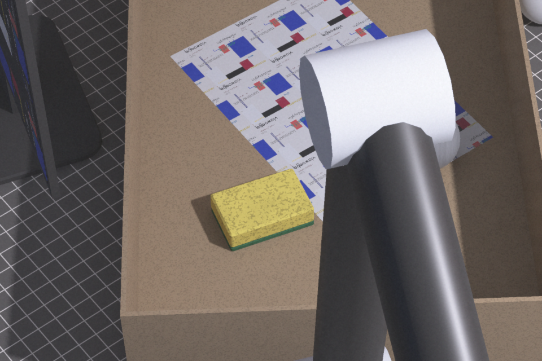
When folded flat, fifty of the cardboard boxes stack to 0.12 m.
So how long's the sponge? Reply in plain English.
Roughly 0.09 m at its longest.
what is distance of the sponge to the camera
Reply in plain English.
1.72 m or so.
